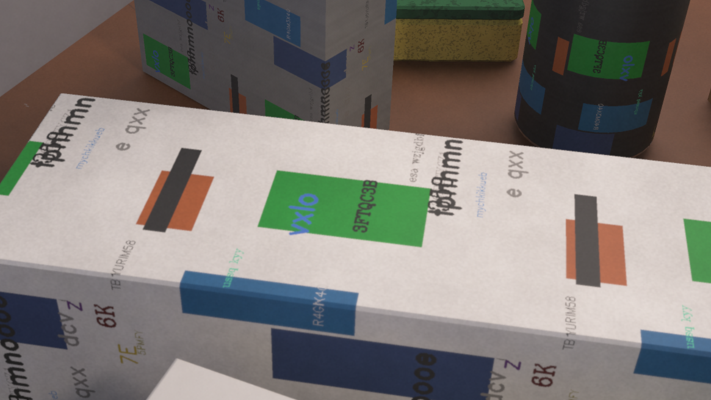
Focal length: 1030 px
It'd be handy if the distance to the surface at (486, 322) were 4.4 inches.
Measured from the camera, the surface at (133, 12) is 17.8 inches away.
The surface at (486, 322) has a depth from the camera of 8.9 inches.
